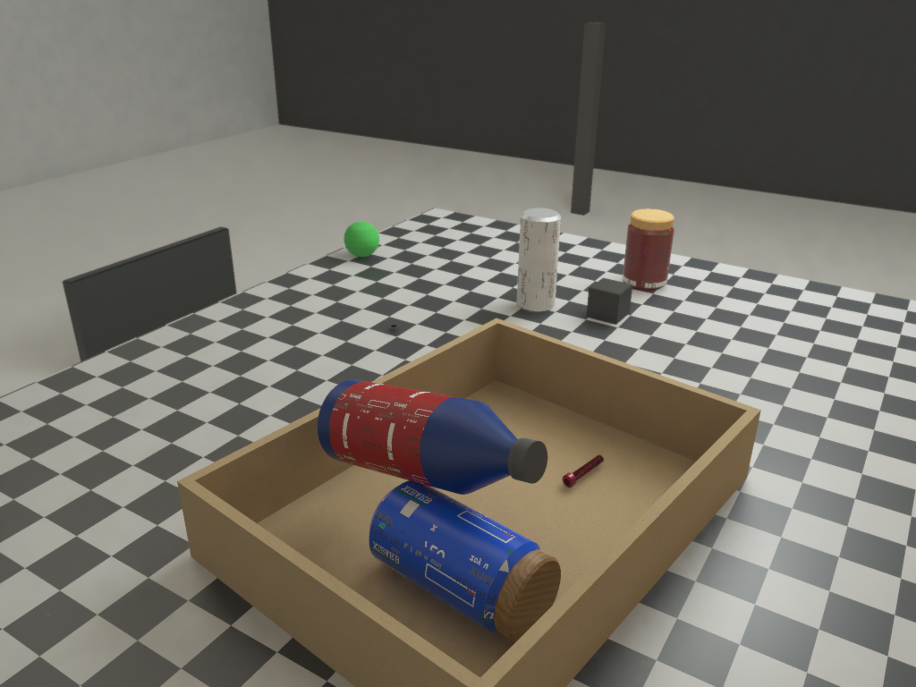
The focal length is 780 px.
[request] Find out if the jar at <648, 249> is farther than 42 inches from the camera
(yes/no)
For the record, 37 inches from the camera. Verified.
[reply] No.
